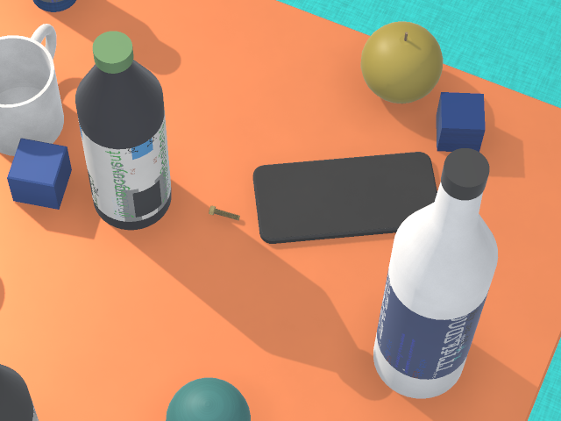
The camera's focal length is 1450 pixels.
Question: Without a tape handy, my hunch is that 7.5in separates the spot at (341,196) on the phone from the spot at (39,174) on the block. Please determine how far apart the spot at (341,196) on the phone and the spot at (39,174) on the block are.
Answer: 10.3in

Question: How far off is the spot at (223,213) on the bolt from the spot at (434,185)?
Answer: 7.4in

